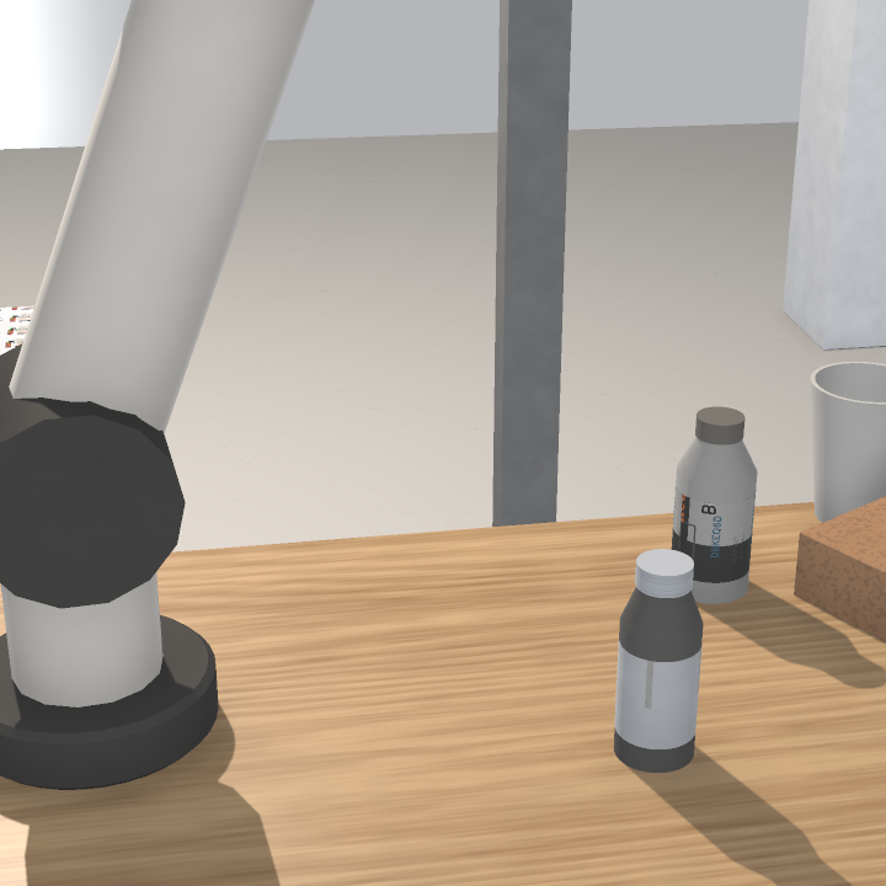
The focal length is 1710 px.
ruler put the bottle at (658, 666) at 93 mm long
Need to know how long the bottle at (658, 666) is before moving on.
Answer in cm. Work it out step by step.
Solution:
Physical size = 9.3 cm (as stated)
So the length is 9.3 cm.
